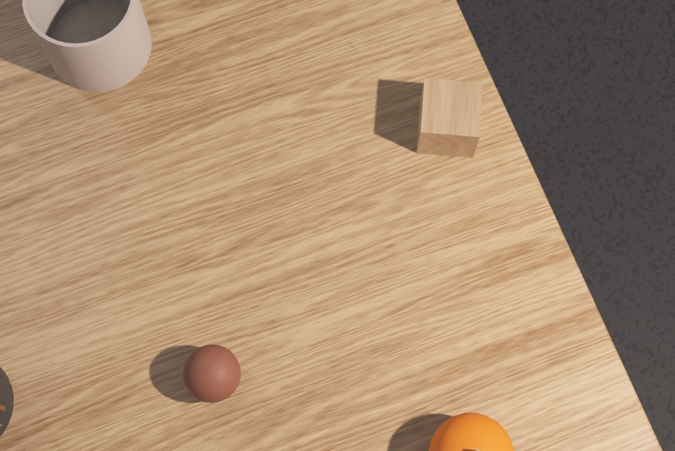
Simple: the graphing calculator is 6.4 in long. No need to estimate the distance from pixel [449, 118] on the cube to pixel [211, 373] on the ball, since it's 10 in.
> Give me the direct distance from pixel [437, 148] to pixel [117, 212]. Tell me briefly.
The straight-line distance between pixel [437, 148] and pixel [117, 212] is 9.7 in.
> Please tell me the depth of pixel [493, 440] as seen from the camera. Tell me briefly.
Measured from the camera, pixel [493, 440] is 29.7 in away.
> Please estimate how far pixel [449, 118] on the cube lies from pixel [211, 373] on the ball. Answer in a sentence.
The vector from pixel [449, 118] on the cube to pixel [211, 373] on the ball has a length of 10 in.
